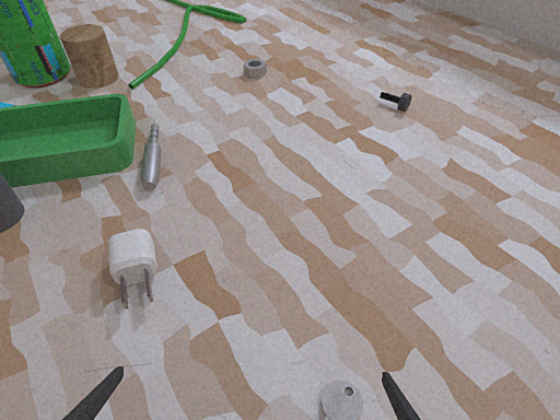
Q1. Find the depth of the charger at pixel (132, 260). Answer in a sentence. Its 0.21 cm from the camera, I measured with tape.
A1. 0.21 cm can't be right. It looks like about 0.21 meters.

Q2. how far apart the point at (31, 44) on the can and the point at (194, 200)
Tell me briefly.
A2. Straight line: 0.23 meters.

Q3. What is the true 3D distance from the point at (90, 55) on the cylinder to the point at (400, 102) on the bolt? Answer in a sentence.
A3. The distance is about 0.27 meters.

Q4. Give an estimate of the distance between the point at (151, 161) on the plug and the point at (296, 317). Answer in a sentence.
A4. They're about 0.15 meters apart.

